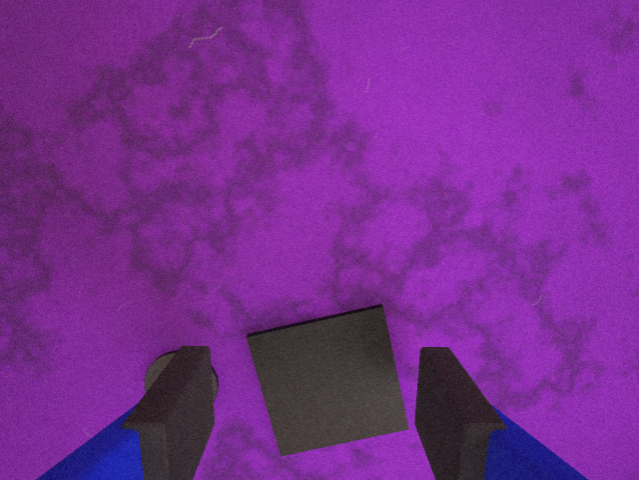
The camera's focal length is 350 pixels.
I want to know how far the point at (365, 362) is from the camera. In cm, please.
11.9cm
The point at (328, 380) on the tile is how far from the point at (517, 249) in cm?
7.7cm
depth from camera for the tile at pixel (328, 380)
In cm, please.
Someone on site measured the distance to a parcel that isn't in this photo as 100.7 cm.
12cm
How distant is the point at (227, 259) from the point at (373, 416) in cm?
7.5cm
